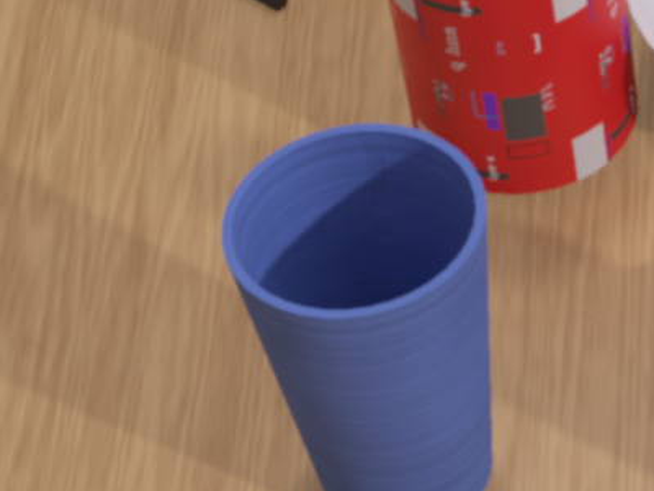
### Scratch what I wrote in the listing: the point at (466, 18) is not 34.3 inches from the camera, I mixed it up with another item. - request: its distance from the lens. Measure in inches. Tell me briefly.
Roughly 38.9 inches from the viewpoint.

